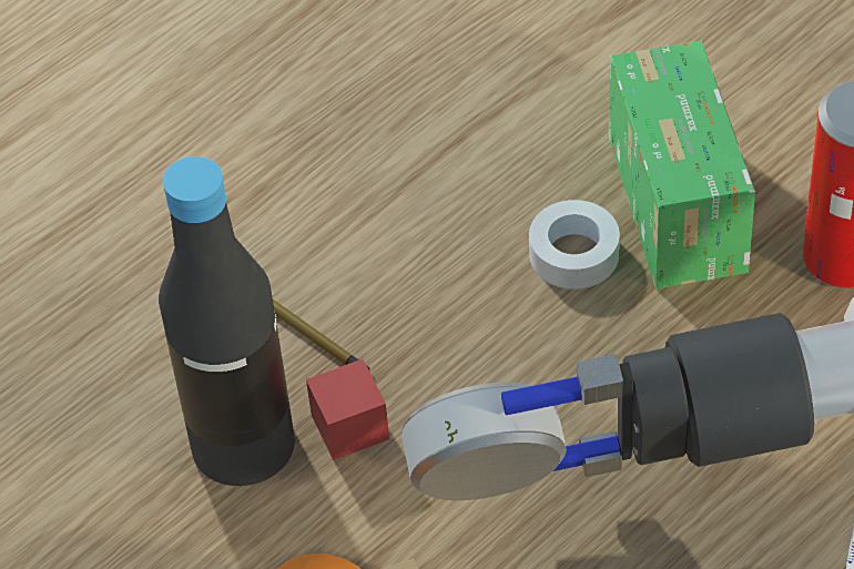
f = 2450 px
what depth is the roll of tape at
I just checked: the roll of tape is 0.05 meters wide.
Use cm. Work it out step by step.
Real size = 5.0 cm, as given
Edges: (529, 244), (618, 244)
Size in the image = 618 - 529 = 89 px
Distance from the camera = focal length · real size / size in the image = 2450 · 5.0 / 89 = 137.6 cm
